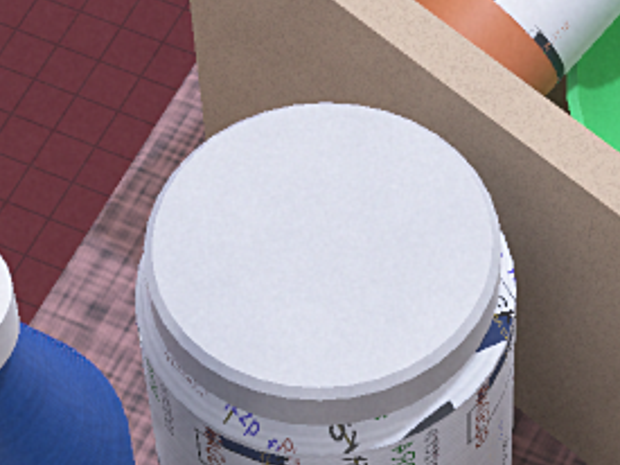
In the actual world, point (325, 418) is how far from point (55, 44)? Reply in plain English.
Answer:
About 125.3 cm.
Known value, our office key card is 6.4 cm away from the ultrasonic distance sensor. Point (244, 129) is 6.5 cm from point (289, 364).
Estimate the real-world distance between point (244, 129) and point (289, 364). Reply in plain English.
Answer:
It comes to 6.5 cm.
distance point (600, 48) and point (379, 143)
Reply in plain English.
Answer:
I get 16.3 cm.
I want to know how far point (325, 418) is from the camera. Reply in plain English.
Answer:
That's 71.3 cm.
